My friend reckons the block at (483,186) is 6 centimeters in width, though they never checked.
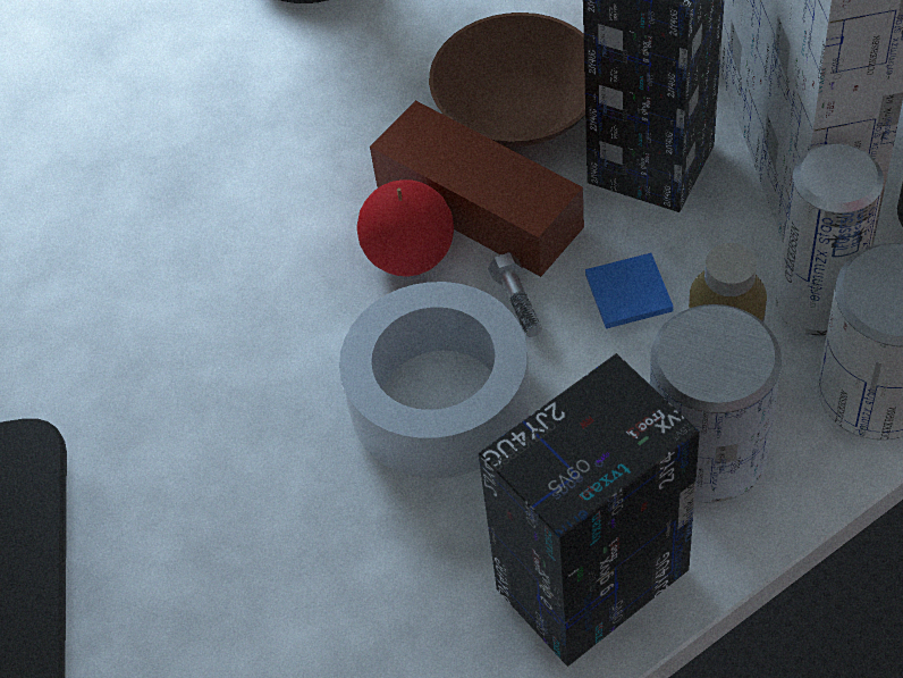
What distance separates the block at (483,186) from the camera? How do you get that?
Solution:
Actual size ≈ 6.4 cm
Edge pixels: (454, 228), (500, 144)
Size in the image = √((500 − 454)² + (228 − 144)²) = 96 px
Focal length ≈ 1670 px
Distance = focal length × actual size ÷ size in the image = 1670 × 6.4 ÷ 96 = 111.3 cm
